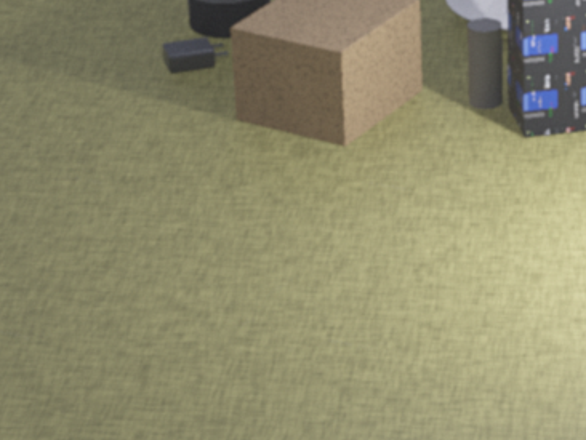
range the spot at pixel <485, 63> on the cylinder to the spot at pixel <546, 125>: 0.1 m.
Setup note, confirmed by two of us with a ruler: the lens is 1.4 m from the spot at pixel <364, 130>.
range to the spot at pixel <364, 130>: 1.4 m.
